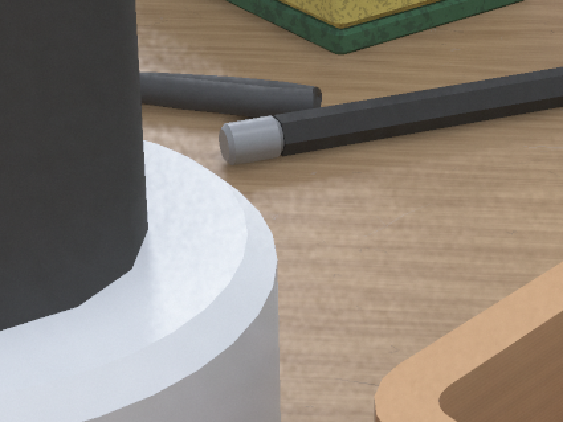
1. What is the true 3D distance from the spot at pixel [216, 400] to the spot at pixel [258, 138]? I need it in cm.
Approximately 12 centimetres
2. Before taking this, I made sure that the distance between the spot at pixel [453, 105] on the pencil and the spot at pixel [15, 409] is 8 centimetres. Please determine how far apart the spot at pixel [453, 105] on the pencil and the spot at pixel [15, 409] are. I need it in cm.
8 centimetres
